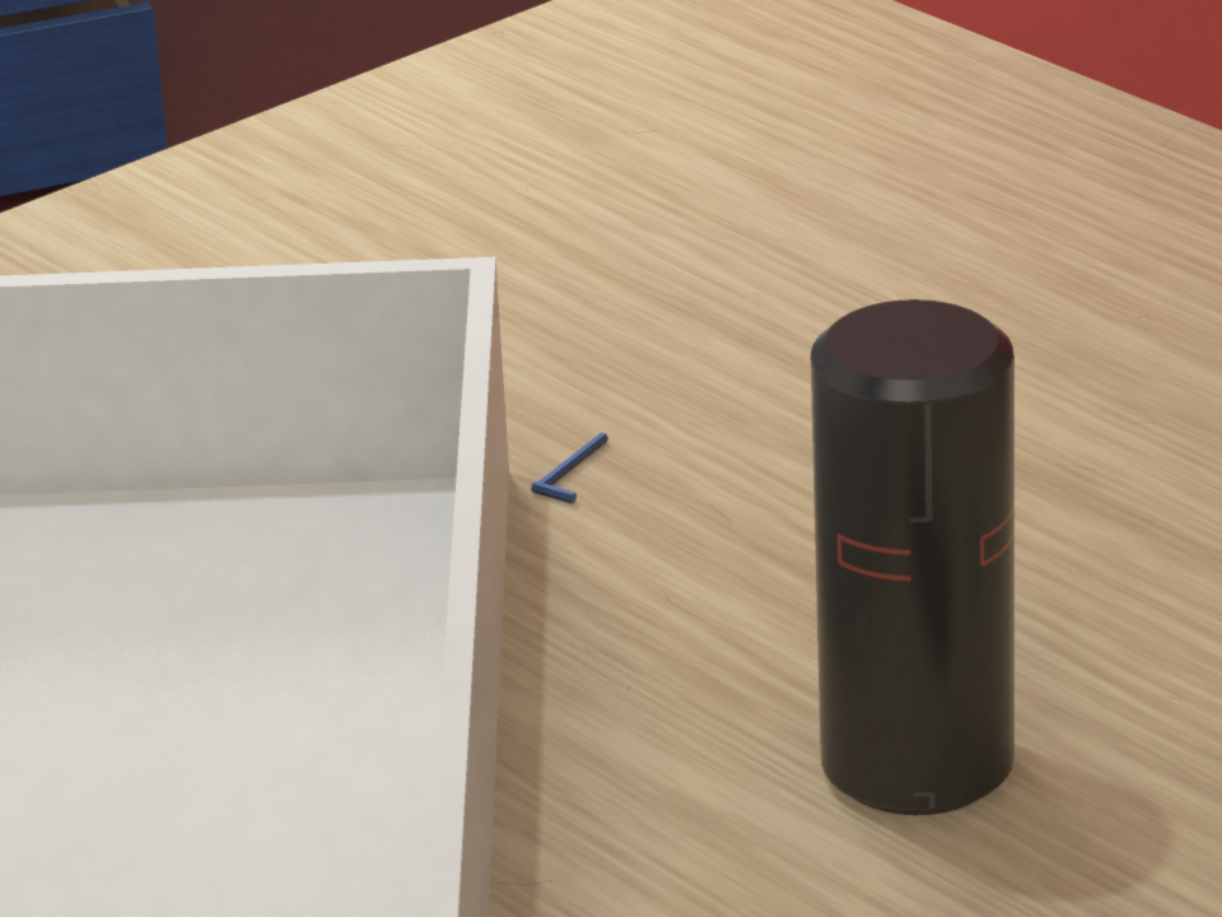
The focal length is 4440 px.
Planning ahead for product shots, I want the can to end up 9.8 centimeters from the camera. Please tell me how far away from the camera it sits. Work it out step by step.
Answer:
Real span ≈ 14.0 cm
Opposite edges: (912, 299), (912, 814)
Span in pixels = 814 − 299 = 515 px
Depth = focal length × real span / span in pixels = 4440 × 14.0 / 515 = 120.7 cm
